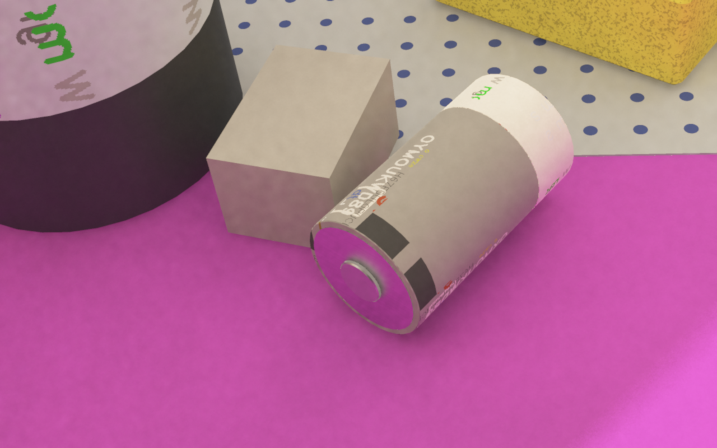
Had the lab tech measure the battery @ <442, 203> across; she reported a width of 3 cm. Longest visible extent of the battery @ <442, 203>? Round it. 6 cm
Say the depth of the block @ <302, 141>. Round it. 26 cm
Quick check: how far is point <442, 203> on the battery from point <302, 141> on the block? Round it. 4 cm
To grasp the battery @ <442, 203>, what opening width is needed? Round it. 3 cm
